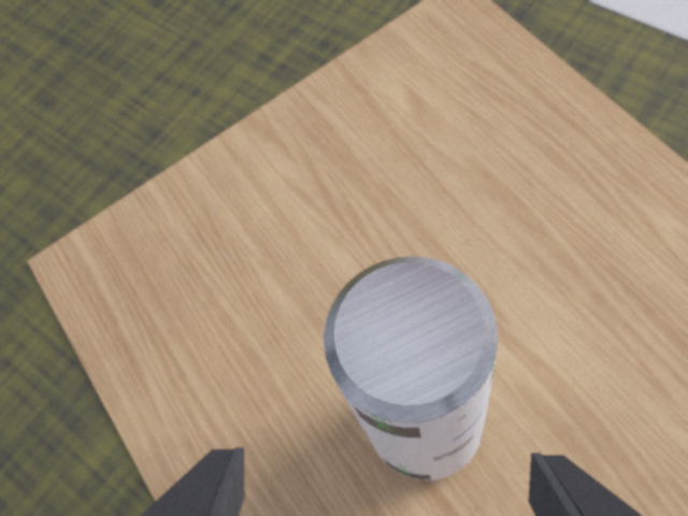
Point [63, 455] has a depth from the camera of 34.8 centimeters.
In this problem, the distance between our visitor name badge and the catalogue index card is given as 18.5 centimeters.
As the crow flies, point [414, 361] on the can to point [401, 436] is 3.3 centimeters.
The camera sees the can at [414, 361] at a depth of 20.3 centimeters.
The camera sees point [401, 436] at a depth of 22.2 centimeters.
